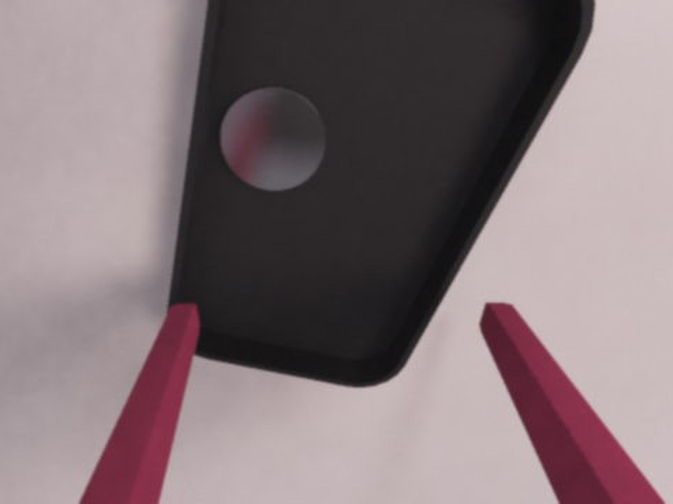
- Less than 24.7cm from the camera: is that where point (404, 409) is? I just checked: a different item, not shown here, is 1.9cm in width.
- Yes.
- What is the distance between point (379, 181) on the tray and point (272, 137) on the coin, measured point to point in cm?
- Approx. 2.7cm.
